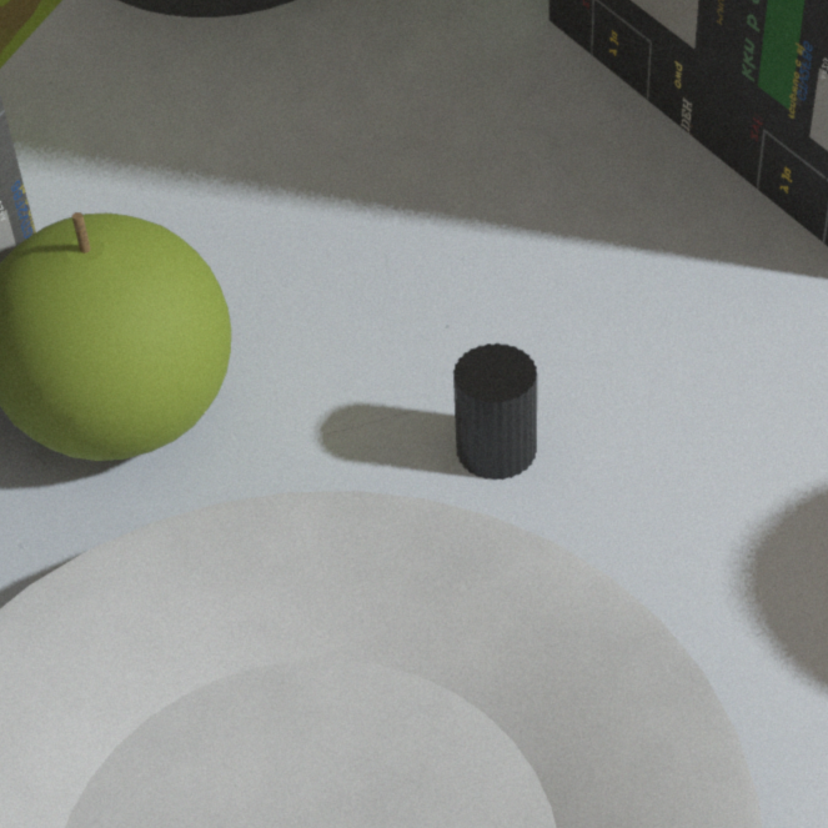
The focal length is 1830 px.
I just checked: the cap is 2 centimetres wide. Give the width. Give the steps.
Physical size = 2.0 cm (given)
No estimate is needed, so the answer is 2.0 cm.
